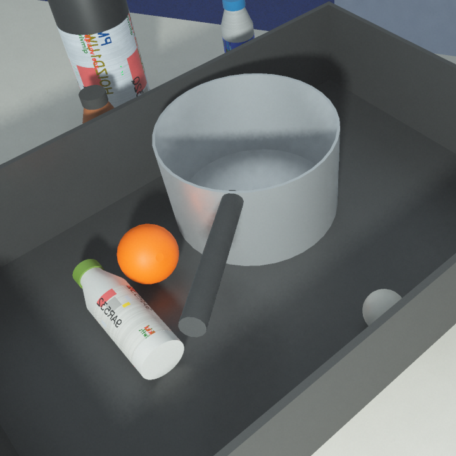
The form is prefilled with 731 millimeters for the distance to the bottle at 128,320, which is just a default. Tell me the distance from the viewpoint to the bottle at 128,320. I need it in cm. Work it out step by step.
Actual size ≈ 4.5 cm
Edge pixels: (106, 332), (144, 301)
Size in pixels = √((144 - 106)² + (332 - 301)²) = 49 px
Focal length ≈ 620 px
Depth = focal length · actual size / size in pixels = 620 · 4.5 / 49 = 56.9 cm
